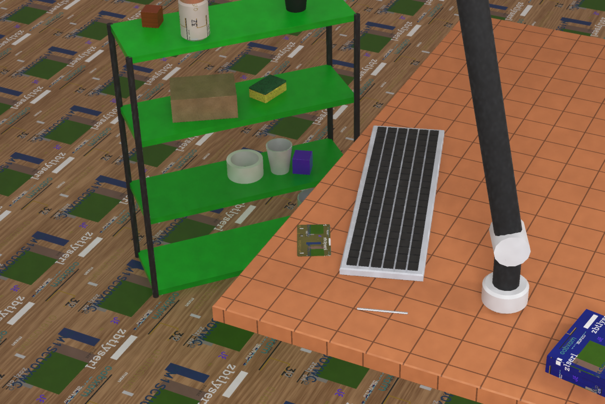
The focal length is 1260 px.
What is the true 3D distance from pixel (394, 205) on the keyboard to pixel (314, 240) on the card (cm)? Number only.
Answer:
16
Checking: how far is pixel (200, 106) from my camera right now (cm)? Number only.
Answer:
316
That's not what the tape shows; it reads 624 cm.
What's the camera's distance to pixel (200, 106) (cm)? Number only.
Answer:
624
